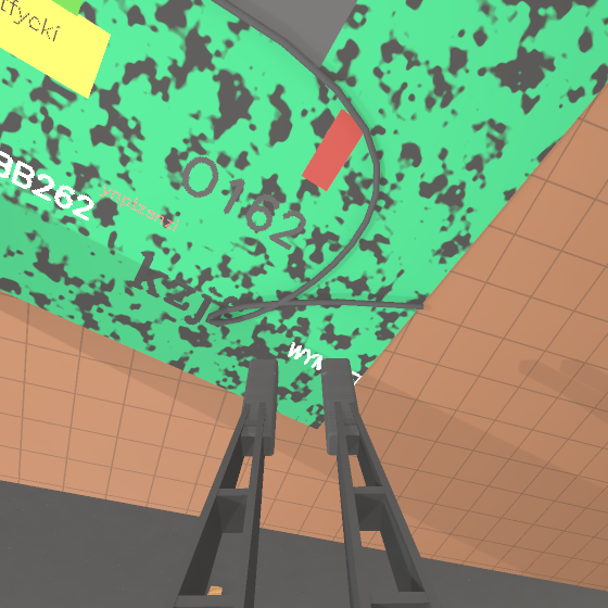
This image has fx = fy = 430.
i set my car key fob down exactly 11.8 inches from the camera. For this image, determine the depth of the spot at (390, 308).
9.6 inches

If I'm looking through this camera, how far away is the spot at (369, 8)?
6.9 inches

